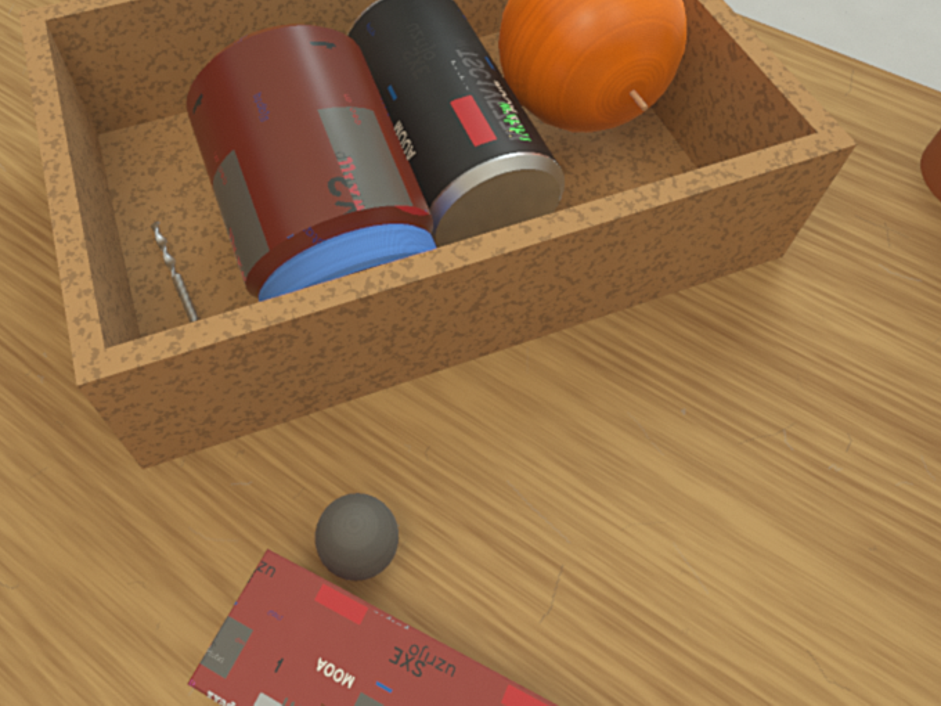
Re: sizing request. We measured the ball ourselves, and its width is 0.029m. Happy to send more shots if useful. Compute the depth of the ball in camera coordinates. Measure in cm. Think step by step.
True size ≈ 2.9 cm (given)
Opposite edges: (314, 537), (397, 537)
Size in the image = 397 - 314 = 83 px
Focal length ≈ 800 px
Distance = focal length * true size / size in the image = 800 * 2.9 / 83 = 28.0 cm
